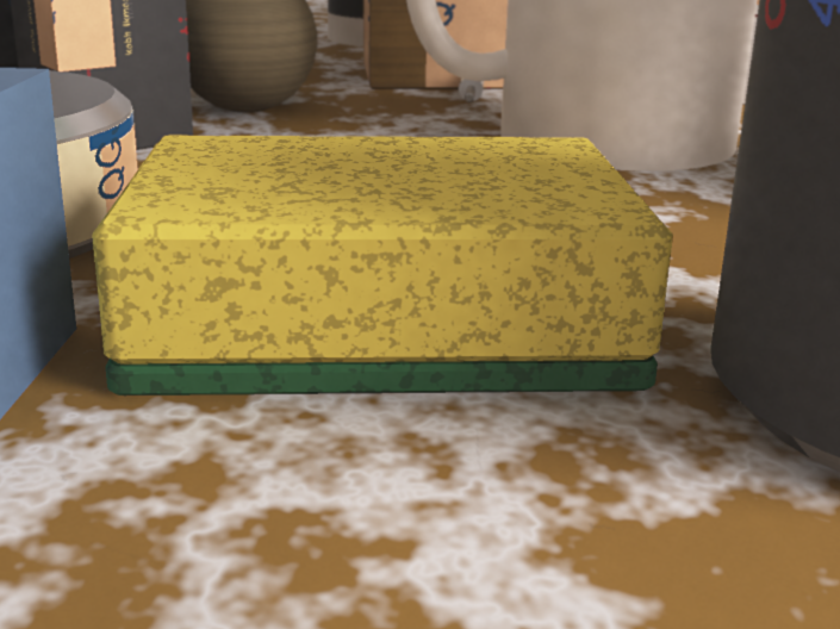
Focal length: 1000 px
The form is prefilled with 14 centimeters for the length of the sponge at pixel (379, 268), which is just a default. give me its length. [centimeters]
10

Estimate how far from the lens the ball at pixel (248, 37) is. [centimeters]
36

